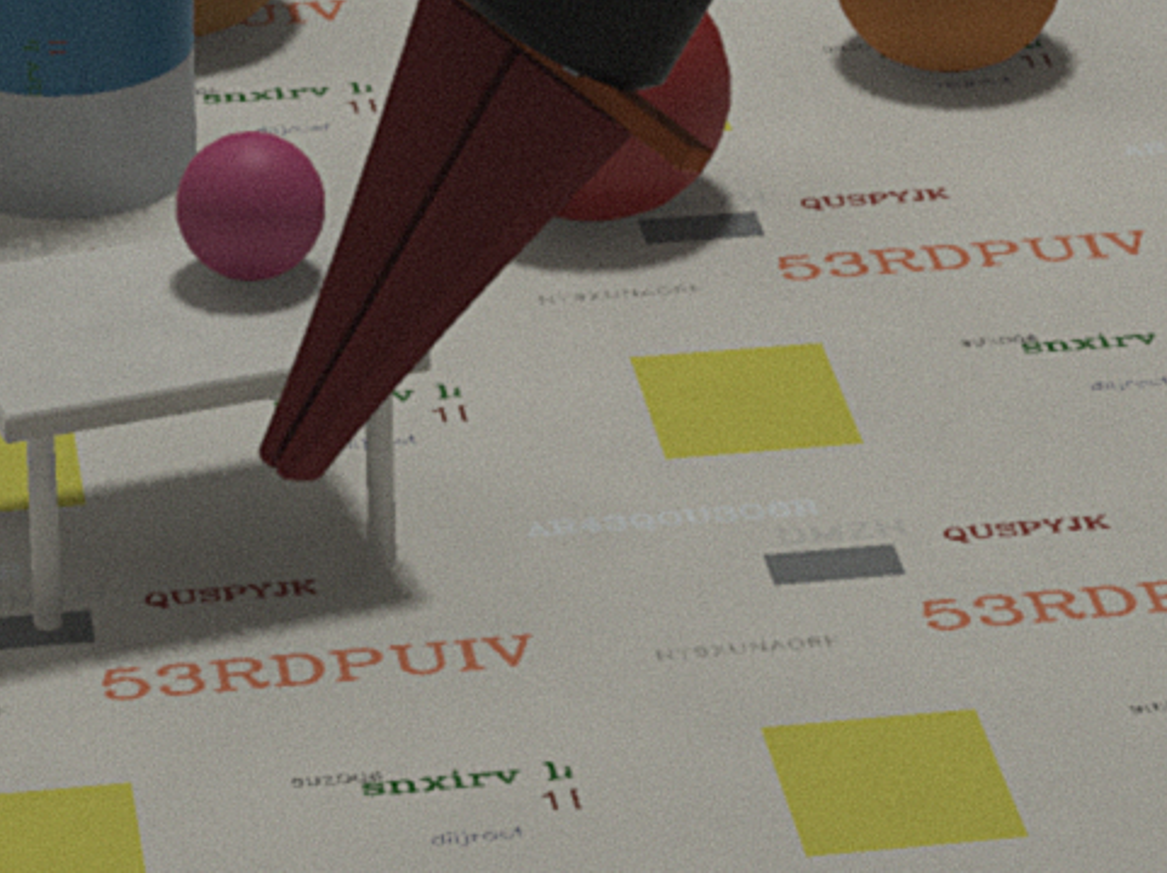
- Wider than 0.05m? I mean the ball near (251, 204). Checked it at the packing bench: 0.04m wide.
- No.
